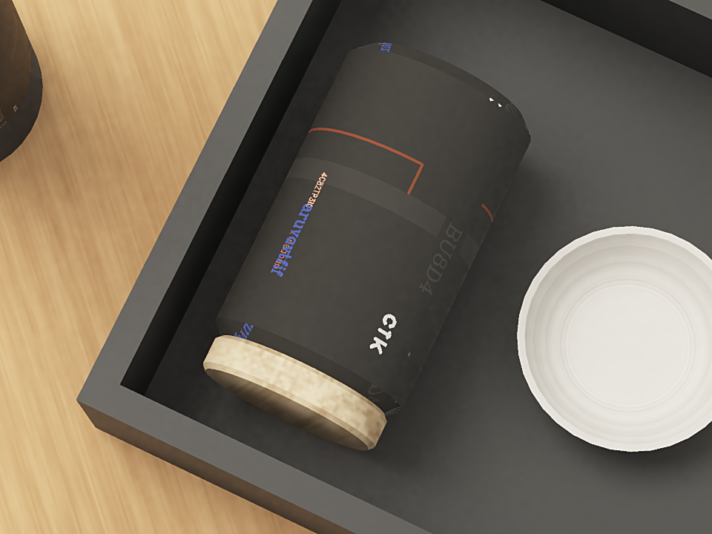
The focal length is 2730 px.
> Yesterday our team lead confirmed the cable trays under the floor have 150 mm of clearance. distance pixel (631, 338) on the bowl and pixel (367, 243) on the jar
137 mm
